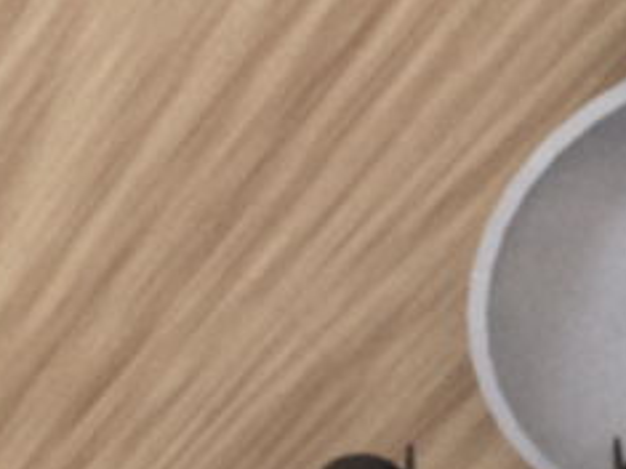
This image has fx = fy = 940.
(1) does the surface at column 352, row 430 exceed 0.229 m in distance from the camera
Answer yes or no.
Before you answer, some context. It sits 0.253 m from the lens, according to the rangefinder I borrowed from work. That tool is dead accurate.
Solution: yes
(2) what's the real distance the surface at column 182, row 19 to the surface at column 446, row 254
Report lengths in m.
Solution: approx. 0.08 m
